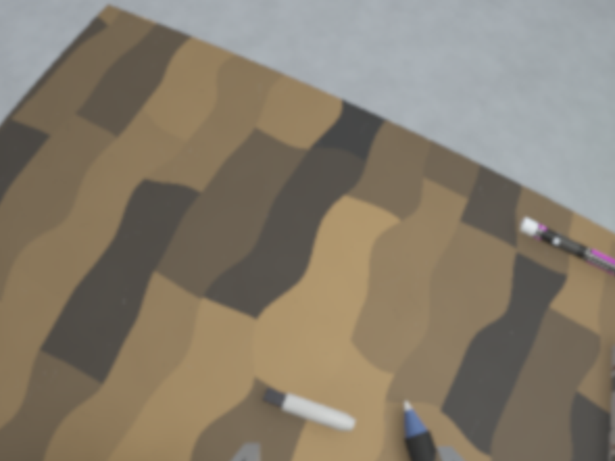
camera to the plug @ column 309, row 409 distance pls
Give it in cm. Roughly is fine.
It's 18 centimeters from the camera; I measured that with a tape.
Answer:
18
